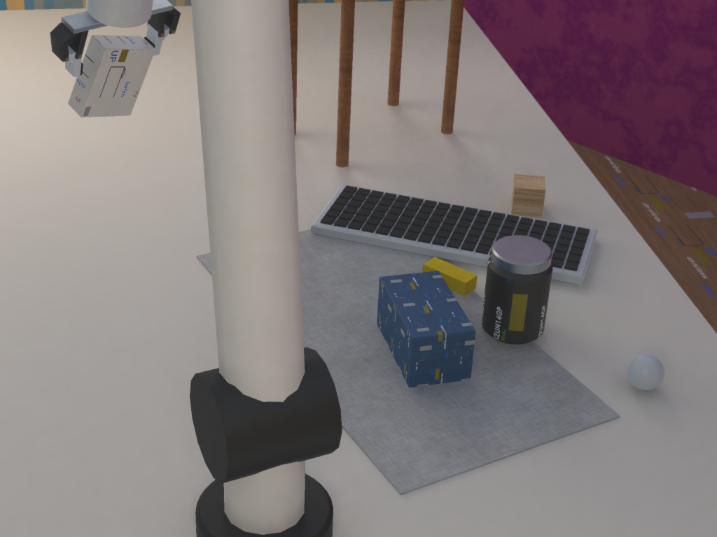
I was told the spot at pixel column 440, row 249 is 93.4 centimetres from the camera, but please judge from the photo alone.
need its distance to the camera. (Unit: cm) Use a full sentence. The distance from the camera to the spot at pixel column 440, row 249 is 156.2 centimetres.
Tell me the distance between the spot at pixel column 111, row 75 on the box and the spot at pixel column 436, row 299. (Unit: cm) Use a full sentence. The distance from the spot at pixel column 111, row 75 on the box to the spot at pixel column 436, row 299 is 42.7 centimetres.
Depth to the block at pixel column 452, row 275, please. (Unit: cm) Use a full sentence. Measured from the camera, the block at pixel column 452, row 275 is 149.6 centimetres away.
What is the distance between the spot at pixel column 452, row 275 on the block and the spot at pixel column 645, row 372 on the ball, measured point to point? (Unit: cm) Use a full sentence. The spot at pixel column 452, row 275 on the block and the spot at pixel column 645, row 372 on the ball are 28.2 centimetres apart.
